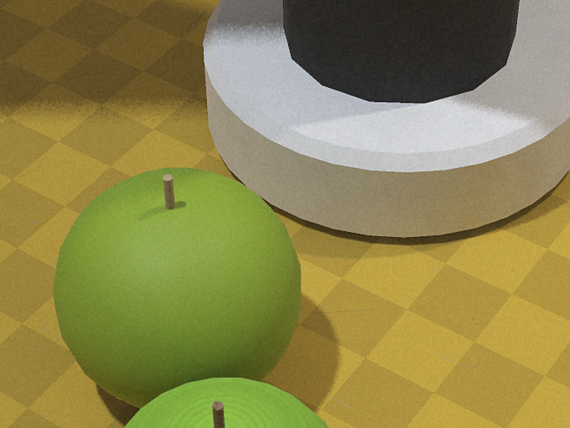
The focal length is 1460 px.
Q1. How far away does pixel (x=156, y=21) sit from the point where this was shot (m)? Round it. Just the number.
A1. 0.54

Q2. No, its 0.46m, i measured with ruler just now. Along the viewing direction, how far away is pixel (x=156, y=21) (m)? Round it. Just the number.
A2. 0.46

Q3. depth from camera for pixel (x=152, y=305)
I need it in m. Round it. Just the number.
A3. 0.31

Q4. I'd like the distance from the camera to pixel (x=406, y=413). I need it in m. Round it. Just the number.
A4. 0.35

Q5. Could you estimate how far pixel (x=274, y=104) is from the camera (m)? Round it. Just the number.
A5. 0.38

